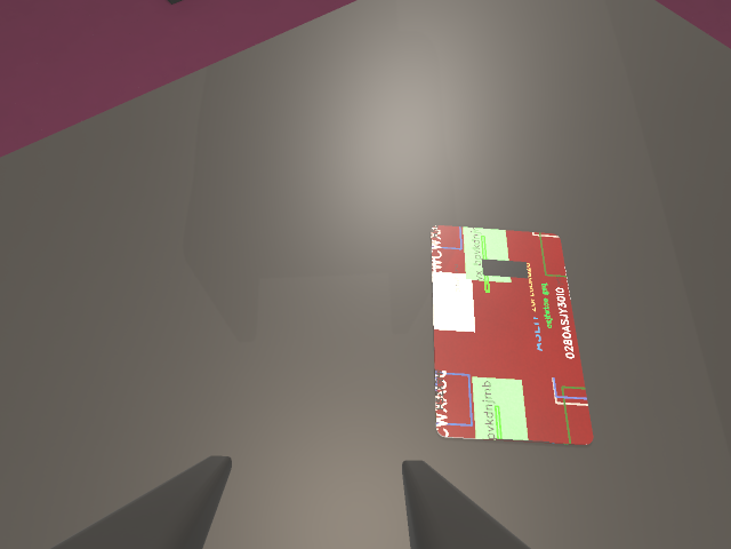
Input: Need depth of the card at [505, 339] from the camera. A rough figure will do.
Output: 20cm
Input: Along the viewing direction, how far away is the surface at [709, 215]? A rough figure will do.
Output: 24cm
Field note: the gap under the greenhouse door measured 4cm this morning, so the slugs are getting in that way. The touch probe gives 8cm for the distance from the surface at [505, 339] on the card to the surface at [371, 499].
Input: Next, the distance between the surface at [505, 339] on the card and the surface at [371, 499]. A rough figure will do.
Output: 8cm
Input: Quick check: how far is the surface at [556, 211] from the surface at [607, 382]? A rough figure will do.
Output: 8cm
